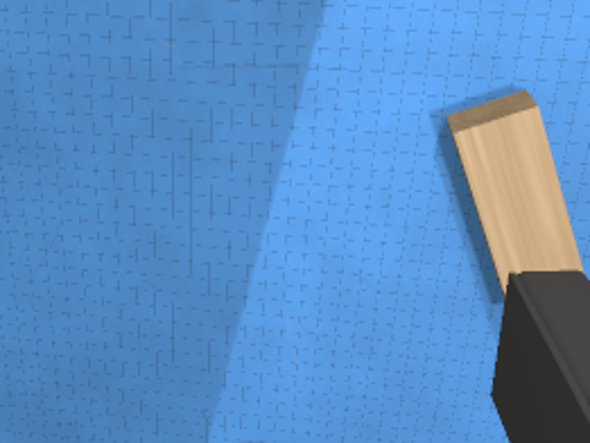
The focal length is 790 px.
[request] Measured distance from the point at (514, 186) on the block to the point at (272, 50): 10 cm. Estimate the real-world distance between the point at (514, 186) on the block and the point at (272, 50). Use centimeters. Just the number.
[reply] 10
